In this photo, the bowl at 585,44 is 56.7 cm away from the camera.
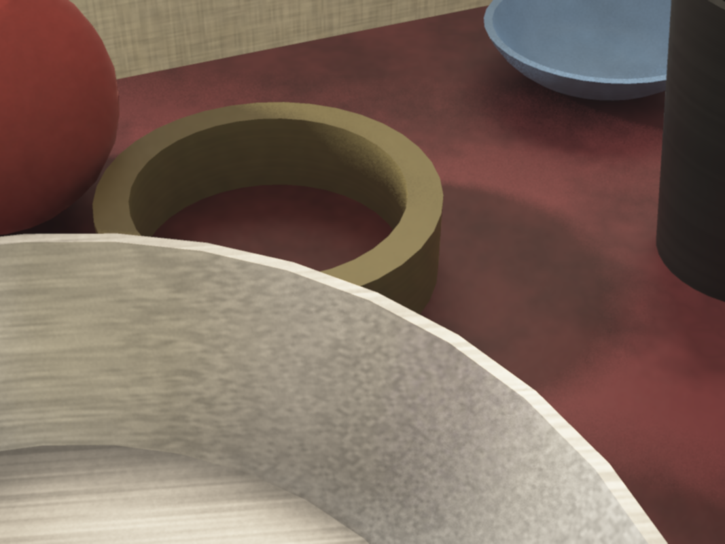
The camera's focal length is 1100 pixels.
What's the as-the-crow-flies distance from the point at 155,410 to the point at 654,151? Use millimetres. 269 mm
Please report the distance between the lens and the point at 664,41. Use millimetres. 562 mm
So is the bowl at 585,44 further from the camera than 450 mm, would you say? Yes
